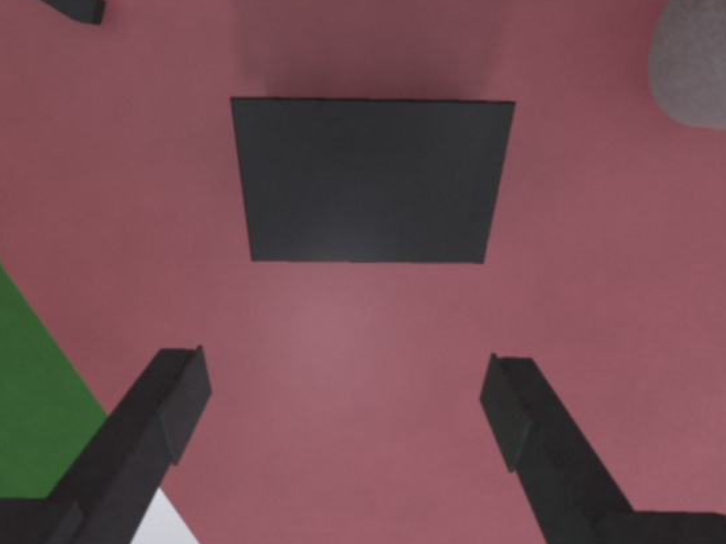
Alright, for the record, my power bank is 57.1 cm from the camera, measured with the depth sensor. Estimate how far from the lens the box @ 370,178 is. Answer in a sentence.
It's 12.2 cm away.

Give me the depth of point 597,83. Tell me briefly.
Estimated at 15.8 cm.

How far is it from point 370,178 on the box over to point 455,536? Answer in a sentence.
My estimate is 36 cm.

